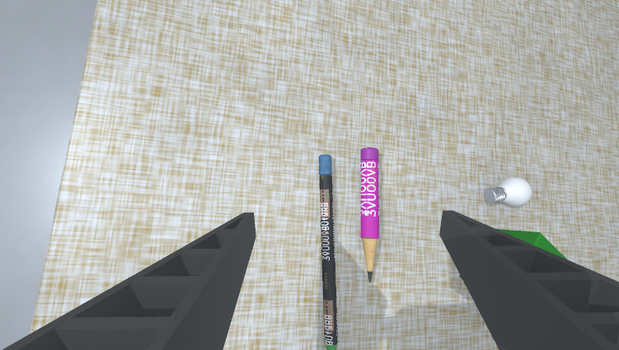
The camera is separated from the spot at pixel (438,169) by 9in.
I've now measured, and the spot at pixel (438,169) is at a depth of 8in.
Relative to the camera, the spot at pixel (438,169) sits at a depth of 8in.
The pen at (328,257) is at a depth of 7in.
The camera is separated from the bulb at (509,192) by 8in.
